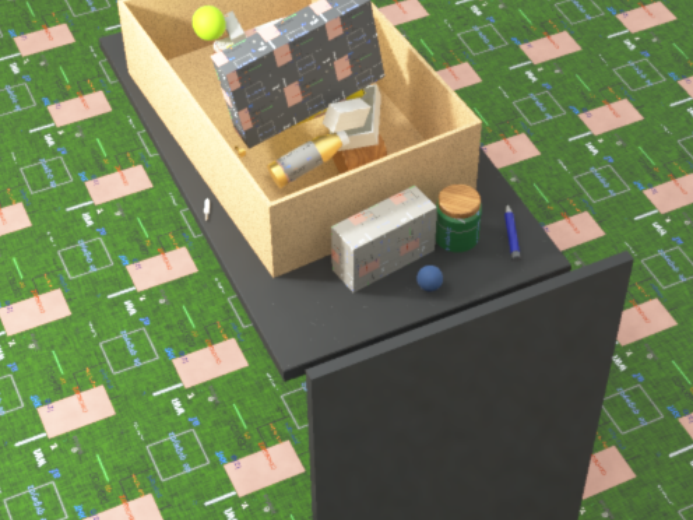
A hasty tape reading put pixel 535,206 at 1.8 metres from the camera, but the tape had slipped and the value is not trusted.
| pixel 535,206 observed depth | 3.45 metres |
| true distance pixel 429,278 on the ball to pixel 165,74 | 0.6 metres |
